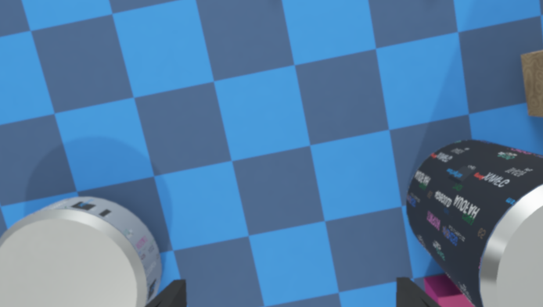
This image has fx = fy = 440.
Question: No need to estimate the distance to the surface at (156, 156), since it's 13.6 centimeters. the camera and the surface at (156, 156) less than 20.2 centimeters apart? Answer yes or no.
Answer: yes

